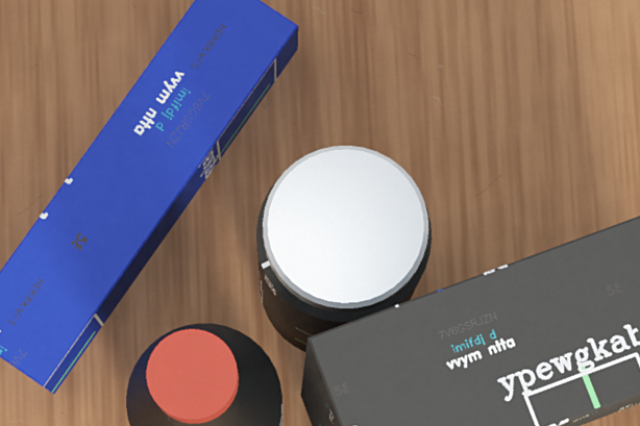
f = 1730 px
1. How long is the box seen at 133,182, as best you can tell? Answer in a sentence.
The overall length of the box seen at 133,182 works out to 20 cm.
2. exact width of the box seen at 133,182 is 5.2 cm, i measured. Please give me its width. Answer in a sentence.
The width of the box seen at 133,182 is 5.2 cm.
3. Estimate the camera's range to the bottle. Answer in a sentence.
The range from the camera to the bottle is 57 cm.
